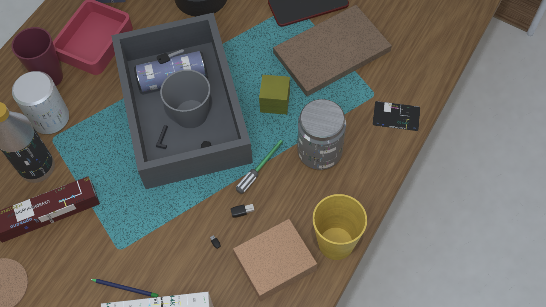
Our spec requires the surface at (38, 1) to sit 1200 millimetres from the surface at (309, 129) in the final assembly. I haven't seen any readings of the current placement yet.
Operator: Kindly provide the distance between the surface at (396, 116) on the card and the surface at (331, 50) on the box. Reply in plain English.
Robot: It's about 185 millimetres.
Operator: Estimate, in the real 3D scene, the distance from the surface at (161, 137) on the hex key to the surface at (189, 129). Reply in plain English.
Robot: Just about 54 millimetres.
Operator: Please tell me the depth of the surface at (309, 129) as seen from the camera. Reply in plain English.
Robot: 1195 millimetres from the camera.
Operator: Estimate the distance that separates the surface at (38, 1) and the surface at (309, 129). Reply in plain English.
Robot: 1546 millimetres or so.
